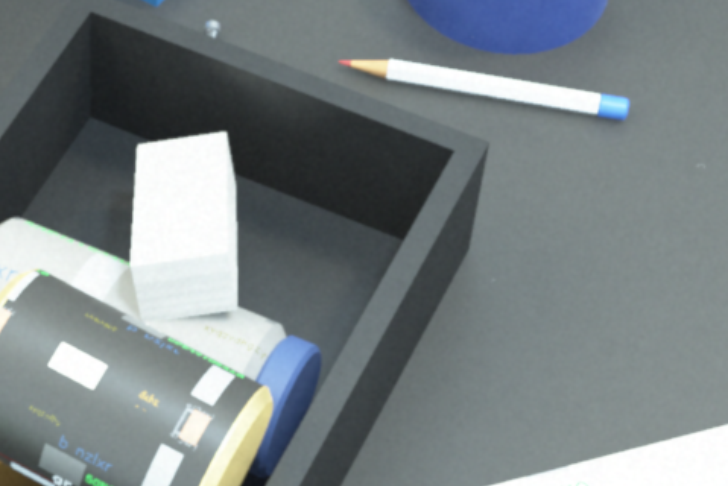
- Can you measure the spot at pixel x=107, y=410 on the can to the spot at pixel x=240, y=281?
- 200 millimeters.
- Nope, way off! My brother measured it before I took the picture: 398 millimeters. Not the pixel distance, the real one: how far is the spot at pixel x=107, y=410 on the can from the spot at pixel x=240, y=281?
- 398 millimeters.
